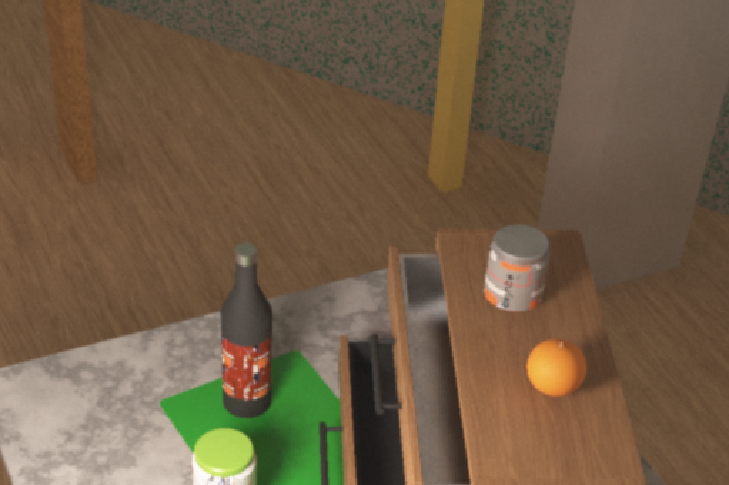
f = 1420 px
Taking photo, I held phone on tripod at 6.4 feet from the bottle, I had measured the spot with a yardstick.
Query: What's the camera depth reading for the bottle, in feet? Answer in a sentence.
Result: I'll go with the given 6.4 feet.
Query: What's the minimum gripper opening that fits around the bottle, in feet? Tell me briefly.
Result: 0.2 feet wide.
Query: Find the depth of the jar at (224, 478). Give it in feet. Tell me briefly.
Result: 6 feet.
